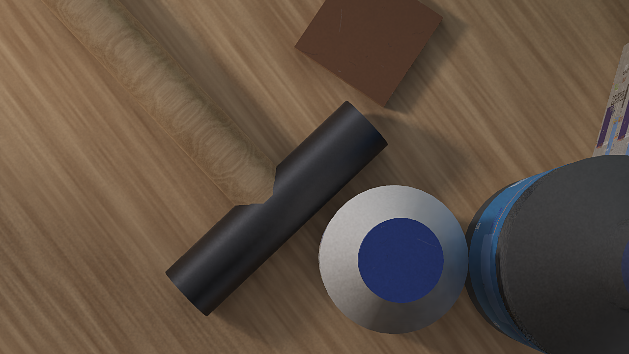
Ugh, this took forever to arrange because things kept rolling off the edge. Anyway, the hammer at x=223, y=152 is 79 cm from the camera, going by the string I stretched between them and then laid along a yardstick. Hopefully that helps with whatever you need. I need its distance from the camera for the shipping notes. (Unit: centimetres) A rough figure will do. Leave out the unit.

79

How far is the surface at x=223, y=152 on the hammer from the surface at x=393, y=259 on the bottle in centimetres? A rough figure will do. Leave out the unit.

17

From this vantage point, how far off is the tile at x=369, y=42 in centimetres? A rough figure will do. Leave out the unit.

81

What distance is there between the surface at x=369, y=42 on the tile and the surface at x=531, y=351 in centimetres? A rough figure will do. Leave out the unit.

16

